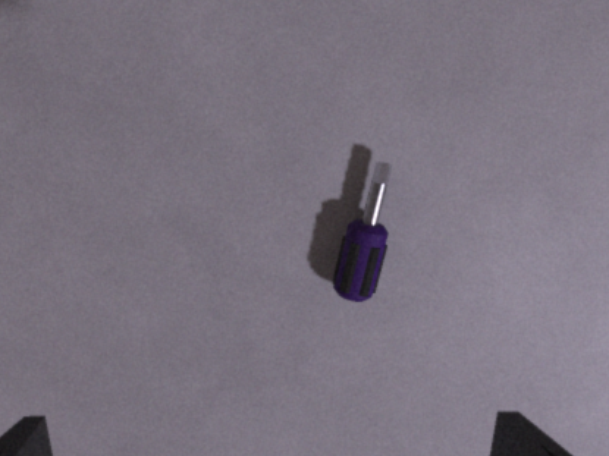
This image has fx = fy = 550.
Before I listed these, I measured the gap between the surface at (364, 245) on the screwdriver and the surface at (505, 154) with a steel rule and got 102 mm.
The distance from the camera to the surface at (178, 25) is 311 mm.
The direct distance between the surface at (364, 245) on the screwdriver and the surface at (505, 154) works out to 102 mm.
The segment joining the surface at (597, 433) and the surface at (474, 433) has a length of 88 mm.
